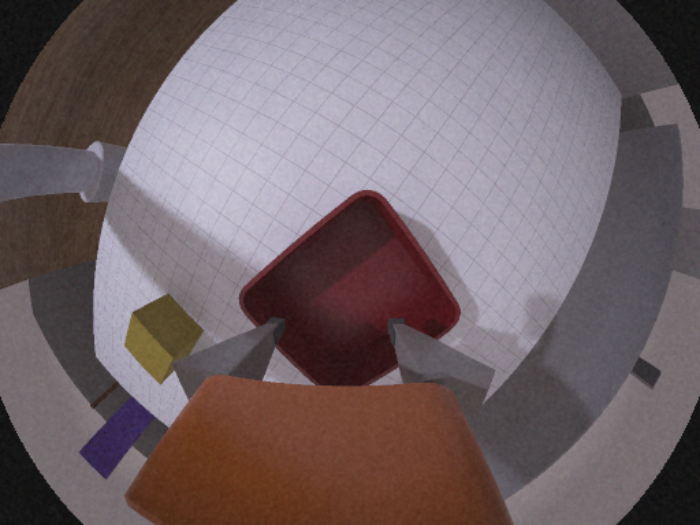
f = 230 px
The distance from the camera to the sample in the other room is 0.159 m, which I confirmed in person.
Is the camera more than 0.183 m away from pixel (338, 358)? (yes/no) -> Yes.
